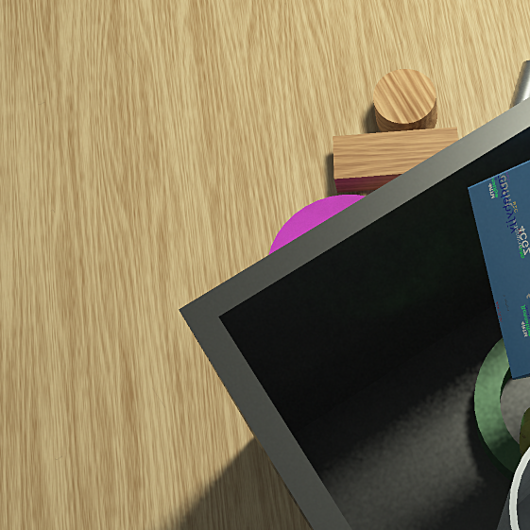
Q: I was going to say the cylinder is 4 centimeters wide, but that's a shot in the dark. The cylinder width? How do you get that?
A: Depth ≈ 86.9 cm
Opposite edges: (373, 102), (435, 97)
Size in pixels = √((435 − 373)² + (102 − 97)²) = 62 px
Focal length ≈ 1310 px
Actual size = depth × size in pixels ÷ focal length = 86.9 × 62 ÷ 1310 = 4.1 cm
